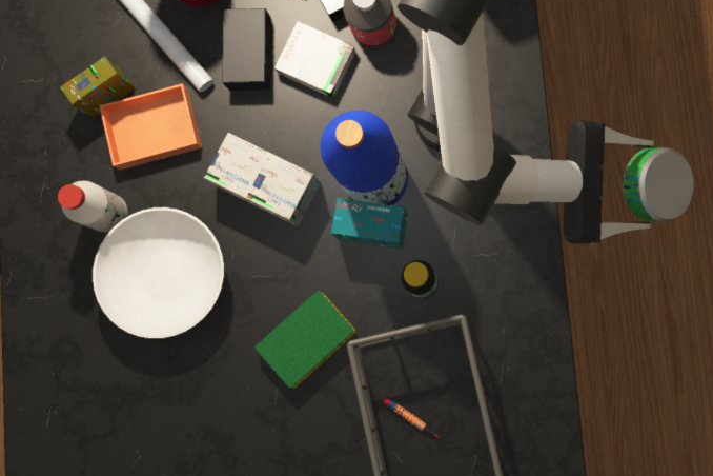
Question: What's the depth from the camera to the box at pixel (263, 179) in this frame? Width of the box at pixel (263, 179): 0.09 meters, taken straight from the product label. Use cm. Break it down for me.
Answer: Real size ≈ 9.0 cm (as stated)
Edges: (251, 202), (274, 156)
Size in the image = √((274 - 251)² + (202 - 156)²) = 51 px
Focal length ≈ 1230 px
Depth = focal length · real size / size in the image = 1230 · 9.0 / 51 = 217.1 cm
